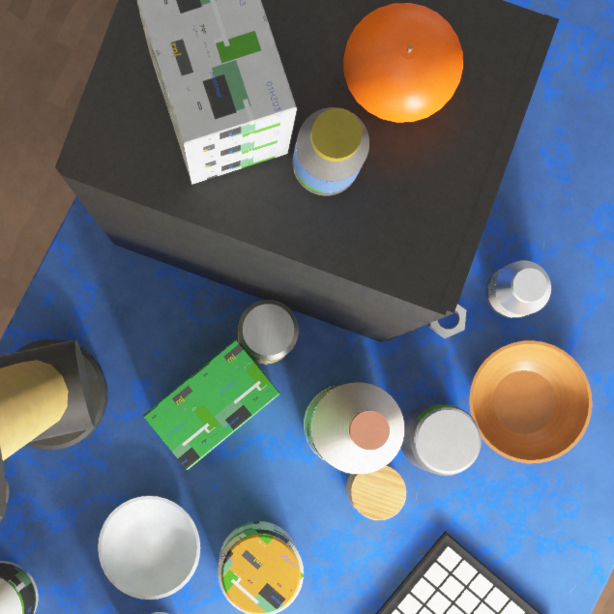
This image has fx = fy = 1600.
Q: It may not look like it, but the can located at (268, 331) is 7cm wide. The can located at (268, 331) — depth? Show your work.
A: Actual size = 7.0 cm (your figure)
Opposite edges: (246, 351), (289, 308)
Size in pixels = √((289 − 246)² + (351 − 308)²) = 61 px
Depth = focal length × actual size ÷ size in pixels = 1600 × 7.0 ÷ 61 = 183.6 cm
